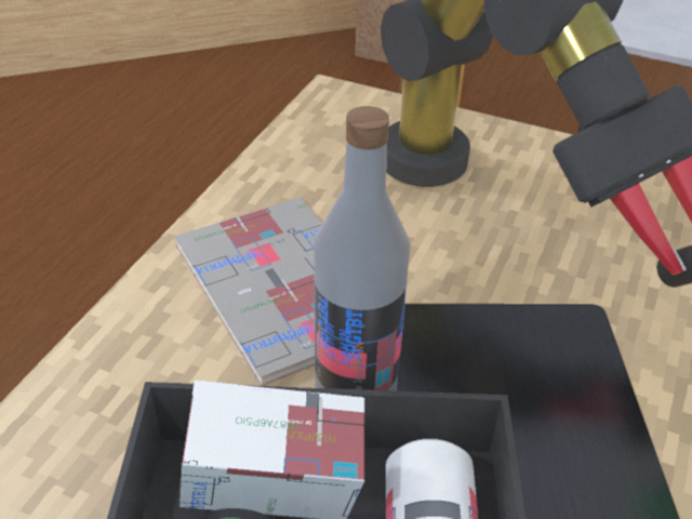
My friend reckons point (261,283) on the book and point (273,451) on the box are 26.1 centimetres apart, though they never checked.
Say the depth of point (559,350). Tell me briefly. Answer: Estimated at 80.9 centimetres.
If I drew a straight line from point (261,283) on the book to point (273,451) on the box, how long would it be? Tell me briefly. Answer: Around 30.9 centimetres.
